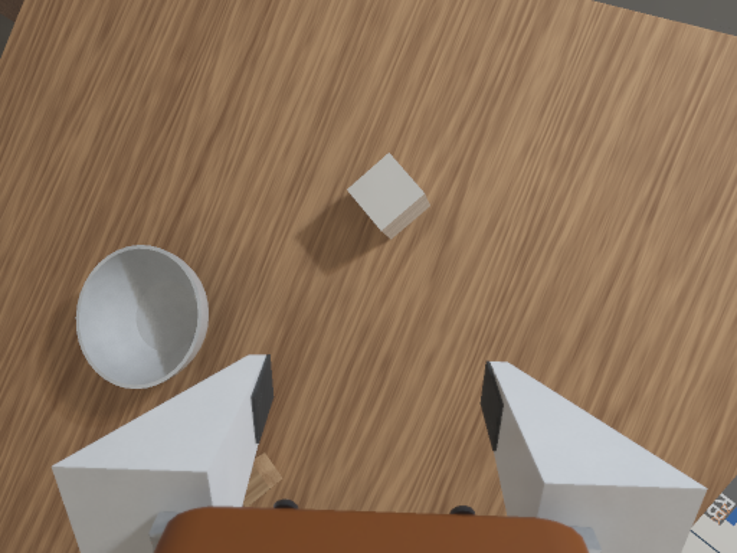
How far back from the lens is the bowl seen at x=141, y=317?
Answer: 43.5 cm
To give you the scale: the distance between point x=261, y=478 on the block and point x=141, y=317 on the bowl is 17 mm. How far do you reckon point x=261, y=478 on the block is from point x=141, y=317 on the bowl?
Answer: It looks closer to 17.4 cm, so I'd double-check that 17 mm.
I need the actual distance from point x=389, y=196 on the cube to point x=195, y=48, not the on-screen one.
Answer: 24.3 cm
